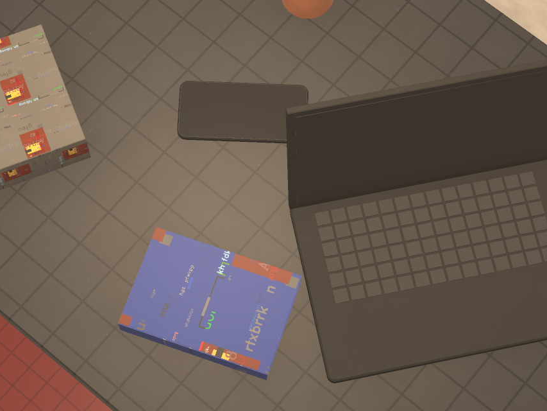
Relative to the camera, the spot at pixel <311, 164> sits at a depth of 1.53 m.
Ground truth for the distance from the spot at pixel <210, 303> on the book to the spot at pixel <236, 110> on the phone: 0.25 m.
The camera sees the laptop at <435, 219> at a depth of 1.63 m.
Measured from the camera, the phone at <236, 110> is 1.68 m away.
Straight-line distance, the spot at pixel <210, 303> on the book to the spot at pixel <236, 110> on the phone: 0.25 m.
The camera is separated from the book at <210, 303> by 1.57 m.
